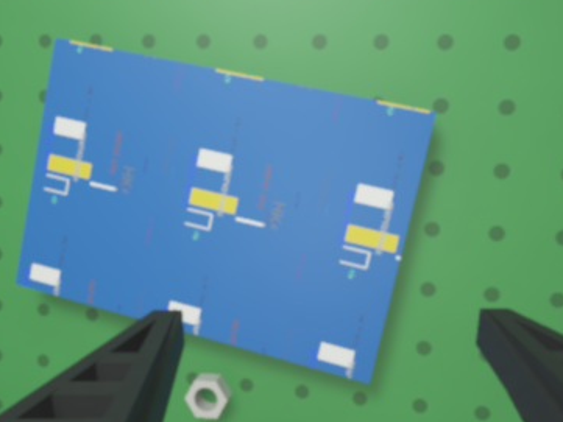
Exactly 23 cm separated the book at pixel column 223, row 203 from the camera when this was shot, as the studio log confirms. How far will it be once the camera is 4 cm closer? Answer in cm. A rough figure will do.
19
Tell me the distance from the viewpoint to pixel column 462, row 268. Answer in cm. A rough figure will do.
23
